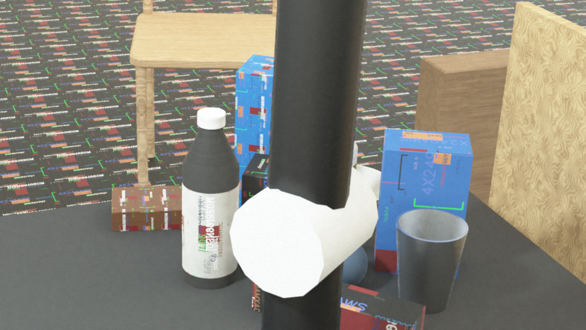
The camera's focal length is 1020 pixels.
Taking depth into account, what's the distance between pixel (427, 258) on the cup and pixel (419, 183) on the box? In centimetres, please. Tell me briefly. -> Around 10 centimetres, point to point.
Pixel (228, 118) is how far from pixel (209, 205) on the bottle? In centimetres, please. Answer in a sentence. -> My estimate is 240.6 centimetres.
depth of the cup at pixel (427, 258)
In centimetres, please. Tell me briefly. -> Close to 108.1 centimetres.
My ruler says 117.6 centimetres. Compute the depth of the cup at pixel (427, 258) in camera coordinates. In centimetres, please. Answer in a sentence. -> It's 117.6 centimetres away.
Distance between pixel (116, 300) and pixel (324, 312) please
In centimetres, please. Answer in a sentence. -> I get 34.1 centimetres.
